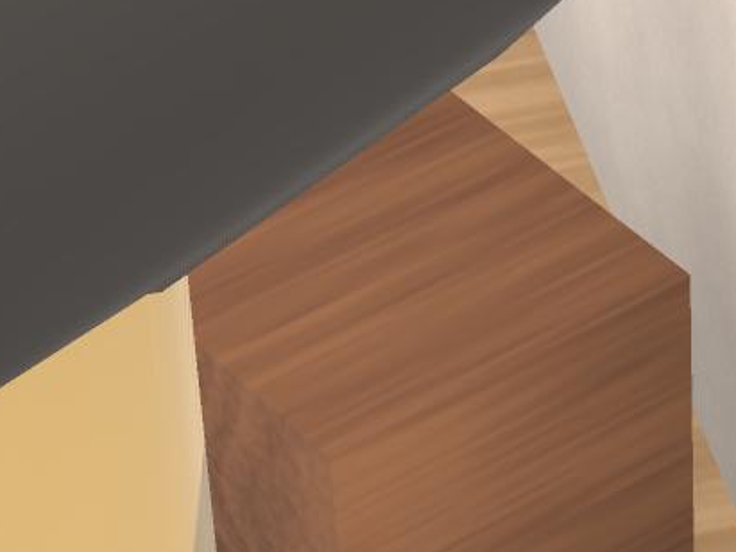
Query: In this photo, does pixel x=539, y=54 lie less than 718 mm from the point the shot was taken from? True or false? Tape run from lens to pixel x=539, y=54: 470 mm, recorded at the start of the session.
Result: True.
